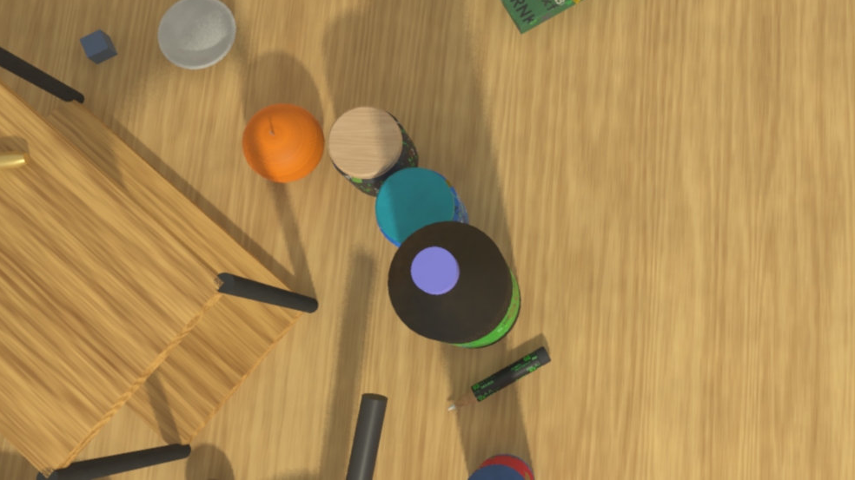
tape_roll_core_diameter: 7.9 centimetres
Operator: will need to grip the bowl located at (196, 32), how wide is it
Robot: about 7.7 centimetres
